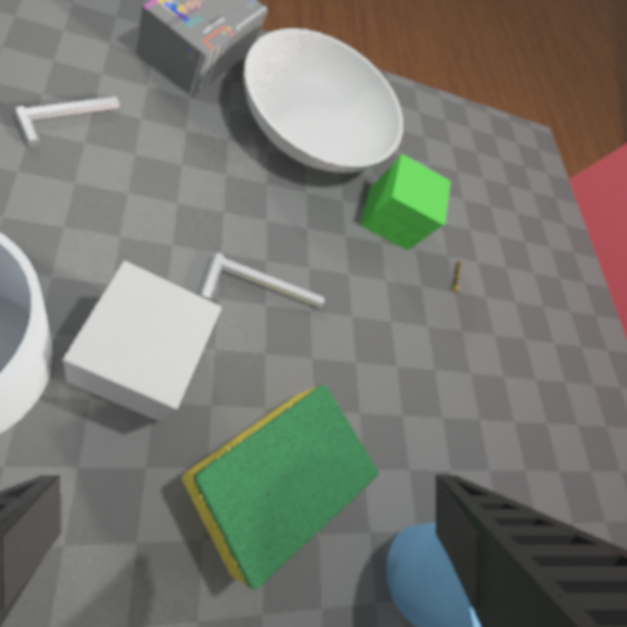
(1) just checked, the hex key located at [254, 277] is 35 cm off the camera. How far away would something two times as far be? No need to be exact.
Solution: That comes to 70 cm.
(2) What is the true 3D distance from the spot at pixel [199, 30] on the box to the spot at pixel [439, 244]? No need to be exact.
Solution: Straight line: 30 cm.
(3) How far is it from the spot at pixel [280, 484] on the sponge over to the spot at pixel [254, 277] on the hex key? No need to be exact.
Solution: Straight line: 15 cm.
